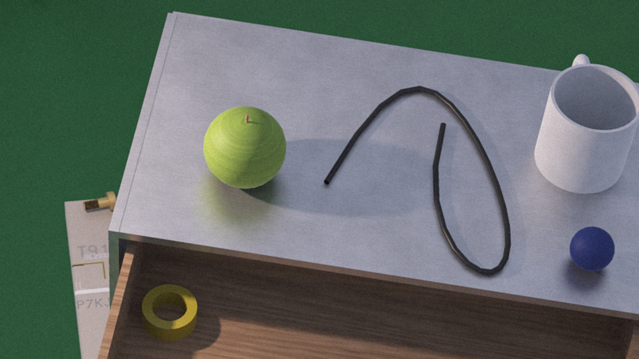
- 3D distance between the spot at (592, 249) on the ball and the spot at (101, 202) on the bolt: 0.76 m
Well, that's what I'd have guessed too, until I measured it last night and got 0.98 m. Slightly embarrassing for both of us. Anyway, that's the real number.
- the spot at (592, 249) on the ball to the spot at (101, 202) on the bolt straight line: 0.98 m
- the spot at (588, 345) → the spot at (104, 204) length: 0.93 m
